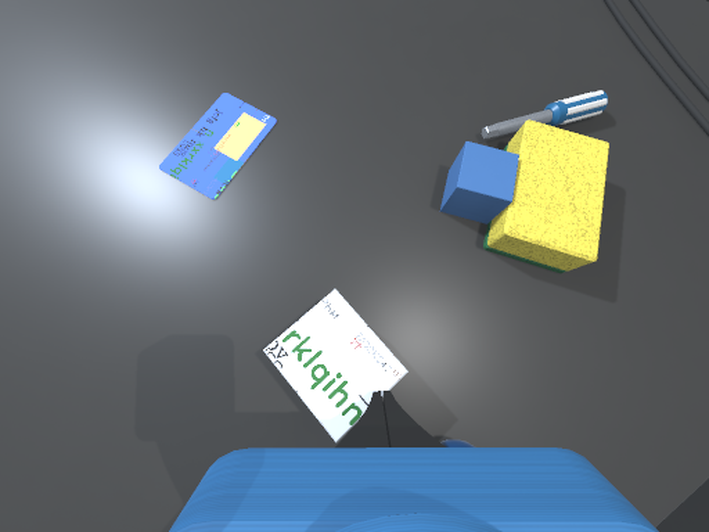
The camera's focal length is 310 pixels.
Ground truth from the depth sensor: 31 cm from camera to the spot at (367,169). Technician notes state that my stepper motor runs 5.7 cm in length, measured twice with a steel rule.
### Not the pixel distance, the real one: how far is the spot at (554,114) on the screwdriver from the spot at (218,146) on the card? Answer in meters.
0.341

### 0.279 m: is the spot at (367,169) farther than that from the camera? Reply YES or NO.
YES.

